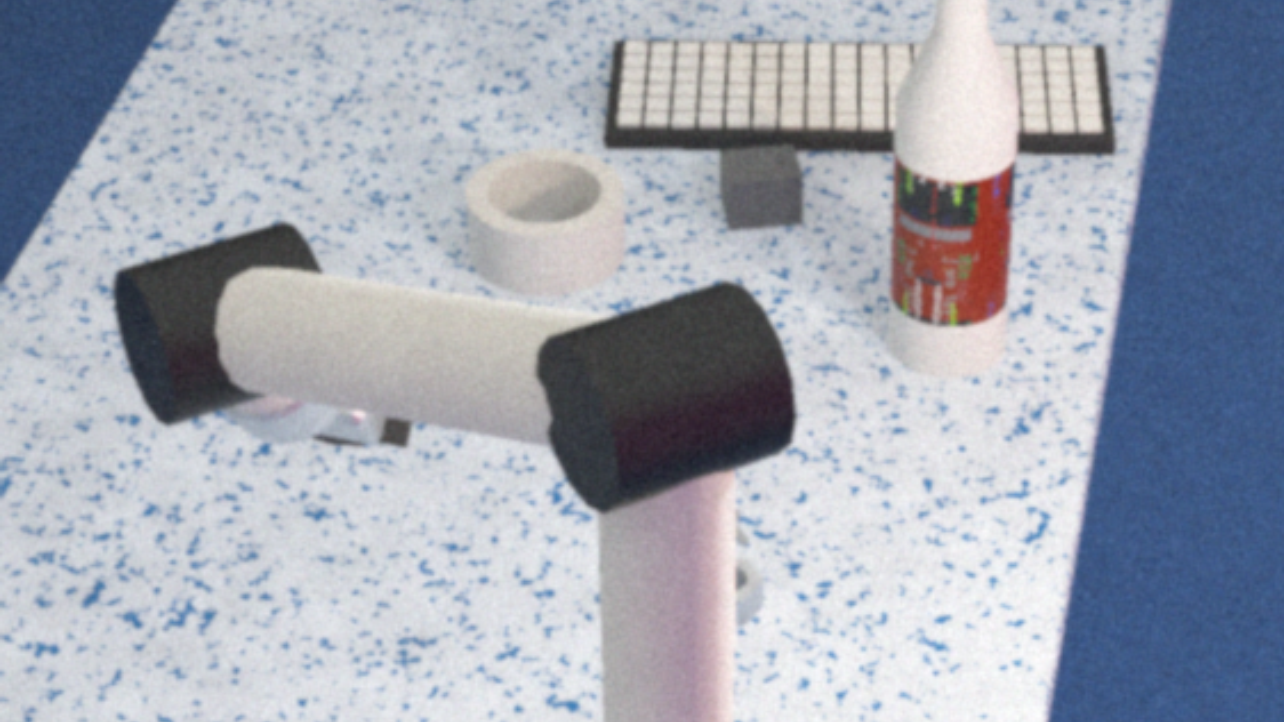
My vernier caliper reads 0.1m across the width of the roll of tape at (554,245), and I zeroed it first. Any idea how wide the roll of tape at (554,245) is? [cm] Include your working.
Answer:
Actual size = 10.0 cm, as given
No estimate is needed, so the answer is 10.0 cm.
